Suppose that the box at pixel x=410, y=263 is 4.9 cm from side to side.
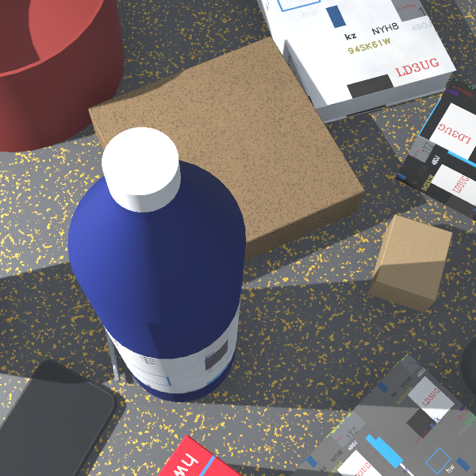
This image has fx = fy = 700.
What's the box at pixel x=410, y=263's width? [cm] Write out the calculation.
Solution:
Physical size ~ 4.9 cm, as given
There's nothing to calculate: the width is 4.9 cm.
